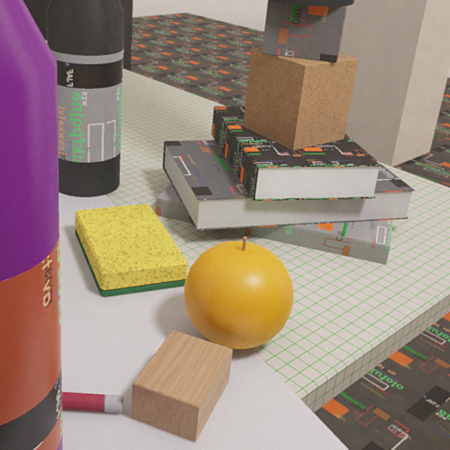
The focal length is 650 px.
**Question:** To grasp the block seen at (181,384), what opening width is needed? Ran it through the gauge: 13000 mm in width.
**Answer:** 13000 mm can't be right. It looks like about 53 mm.

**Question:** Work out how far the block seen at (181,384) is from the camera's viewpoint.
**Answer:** 392 mm

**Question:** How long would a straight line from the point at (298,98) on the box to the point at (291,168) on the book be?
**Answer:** 66 mm

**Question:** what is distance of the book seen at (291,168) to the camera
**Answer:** 582 mm

